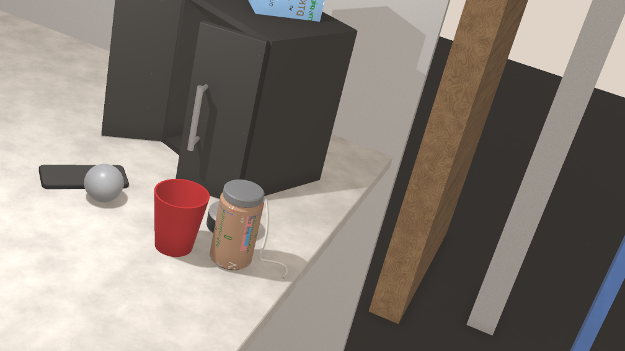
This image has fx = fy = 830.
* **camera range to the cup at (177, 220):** 1.3 m
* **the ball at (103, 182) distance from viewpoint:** 1.4 m
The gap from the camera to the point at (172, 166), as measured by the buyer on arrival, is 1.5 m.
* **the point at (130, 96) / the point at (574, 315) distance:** 2 m
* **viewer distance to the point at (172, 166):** 1.5 m
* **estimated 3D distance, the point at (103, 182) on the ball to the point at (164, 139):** 0.3 m
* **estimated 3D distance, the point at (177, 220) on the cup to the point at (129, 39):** 0.4 m
